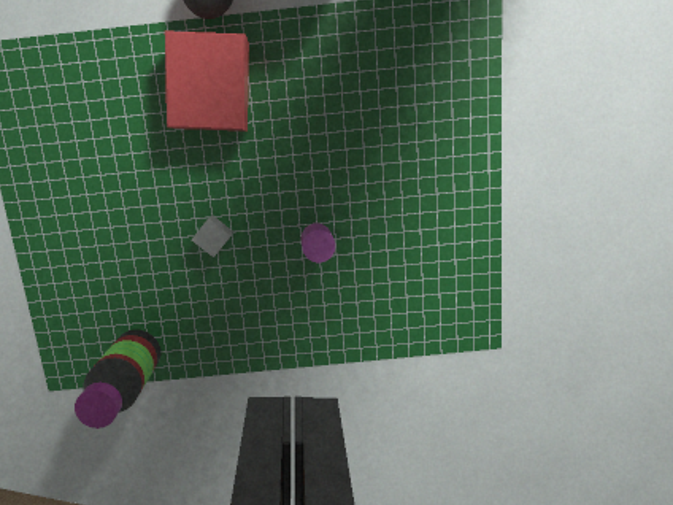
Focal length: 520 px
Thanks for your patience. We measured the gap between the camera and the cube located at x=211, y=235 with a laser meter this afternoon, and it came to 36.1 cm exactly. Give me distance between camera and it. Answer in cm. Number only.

36.1

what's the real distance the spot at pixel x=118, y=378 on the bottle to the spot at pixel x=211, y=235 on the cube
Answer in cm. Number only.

11.4

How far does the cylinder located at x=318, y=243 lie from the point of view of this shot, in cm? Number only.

35.8

